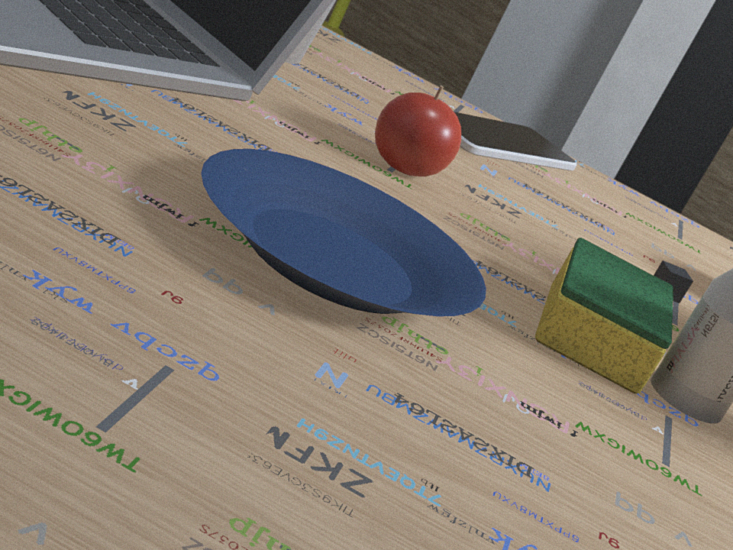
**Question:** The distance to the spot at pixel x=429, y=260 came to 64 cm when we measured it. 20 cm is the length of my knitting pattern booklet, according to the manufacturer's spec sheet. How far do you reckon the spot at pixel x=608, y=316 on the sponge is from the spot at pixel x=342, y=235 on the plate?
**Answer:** 14 cm

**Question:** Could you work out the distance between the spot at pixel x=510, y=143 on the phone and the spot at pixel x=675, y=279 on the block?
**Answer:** 20 cm

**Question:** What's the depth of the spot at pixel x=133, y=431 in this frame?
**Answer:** 41 cm

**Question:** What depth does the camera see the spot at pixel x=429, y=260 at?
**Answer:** 64 cm

